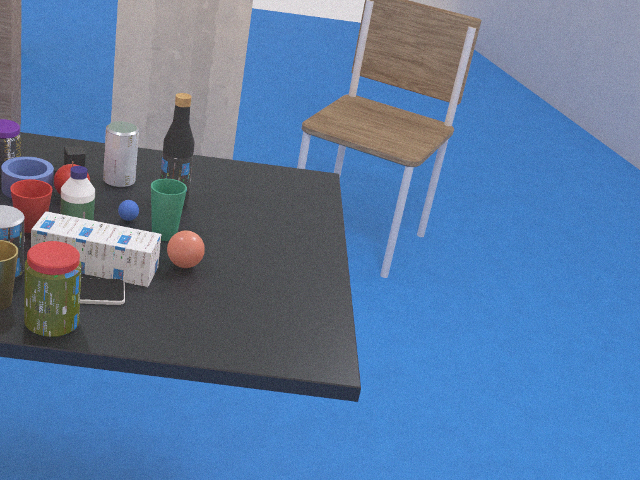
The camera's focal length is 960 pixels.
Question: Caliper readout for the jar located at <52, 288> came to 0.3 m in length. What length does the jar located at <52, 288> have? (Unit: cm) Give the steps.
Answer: Physical span: about 30.0 cm (your figure)
Answer: 30.0 cm
